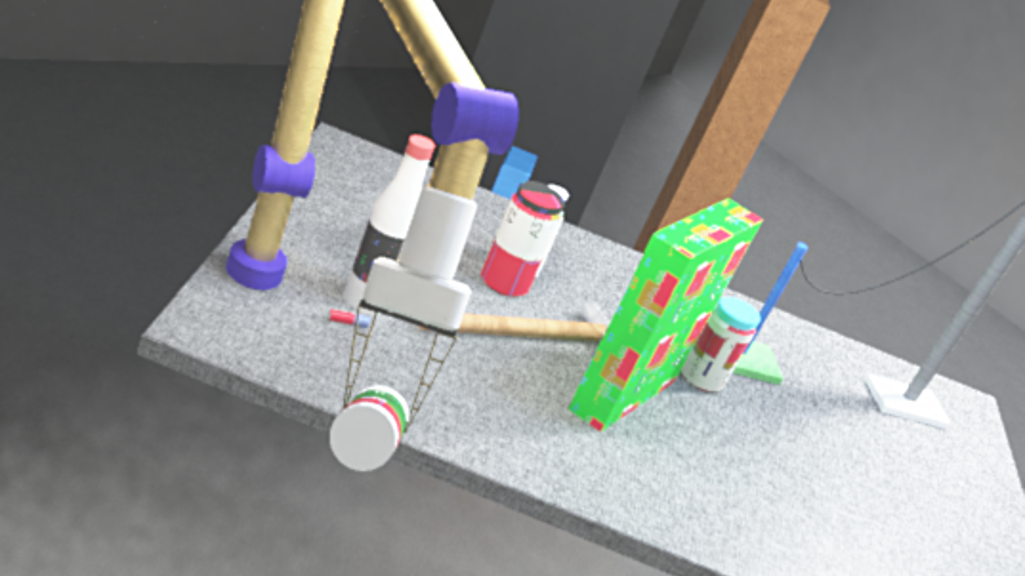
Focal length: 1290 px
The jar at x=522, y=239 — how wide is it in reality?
It measures about 2.7 inches.

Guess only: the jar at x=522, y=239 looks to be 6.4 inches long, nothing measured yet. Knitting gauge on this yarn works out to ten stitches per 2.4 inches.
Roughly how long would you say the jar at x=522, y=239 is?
It comes to about 6.2 inches.

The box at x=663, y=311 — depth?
I'd say 58.3 inches.

